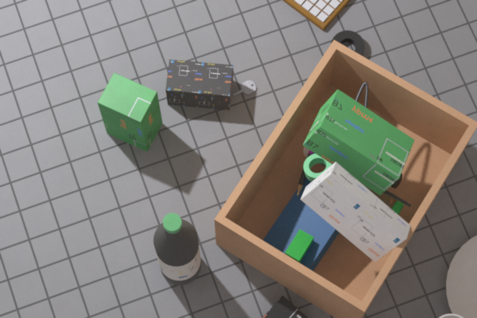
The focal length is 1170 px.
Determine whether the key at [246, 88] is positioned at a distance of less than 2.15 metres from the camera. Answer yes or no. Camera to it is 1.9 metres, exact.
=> yes
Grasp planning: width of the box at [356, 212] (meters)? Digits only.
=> 0.08
